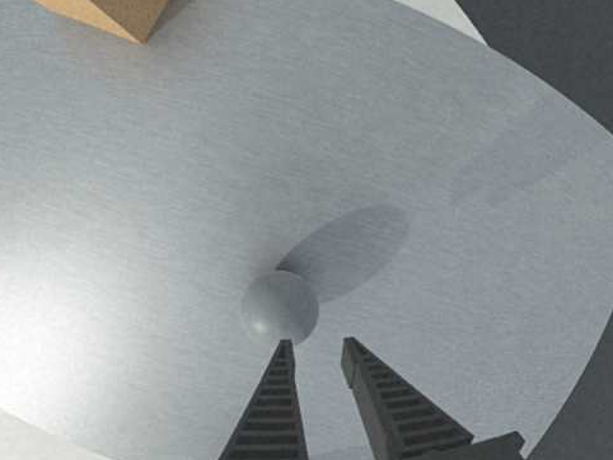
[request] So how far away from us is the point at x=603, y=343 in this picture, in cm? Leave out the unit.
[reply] 122.1
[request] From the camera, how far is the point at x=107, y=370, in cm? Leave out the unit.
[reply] 19.3
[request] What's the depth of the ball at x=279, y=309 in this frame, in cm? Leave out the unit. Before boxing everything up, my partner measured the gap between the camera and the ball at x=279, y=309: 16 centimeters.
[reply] 16
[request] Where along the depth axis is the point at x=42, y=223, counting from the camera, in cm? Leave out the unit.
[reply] 17.5
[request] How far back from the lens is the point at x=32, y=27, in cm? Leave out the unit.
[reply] 14.7
